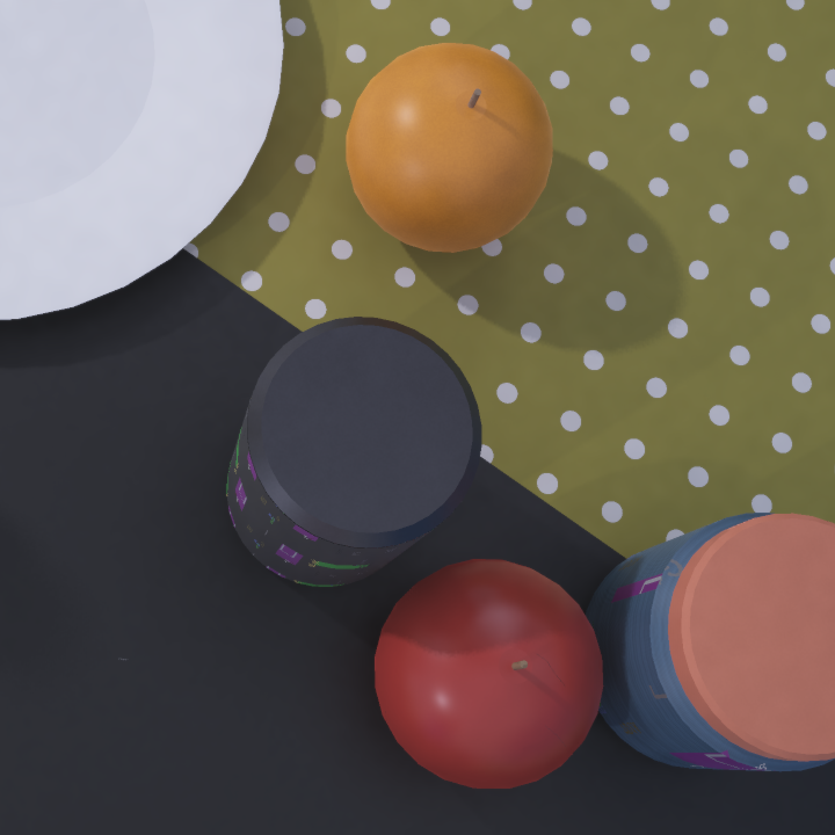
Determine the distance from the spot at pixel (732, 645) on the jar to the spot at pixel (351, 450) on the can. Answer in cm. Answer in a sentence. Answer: It comes to 13.5 centimetres.
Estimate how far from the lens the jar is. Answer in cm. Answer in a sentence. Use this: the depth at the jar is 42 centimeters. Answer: It's 42 centimetres away.
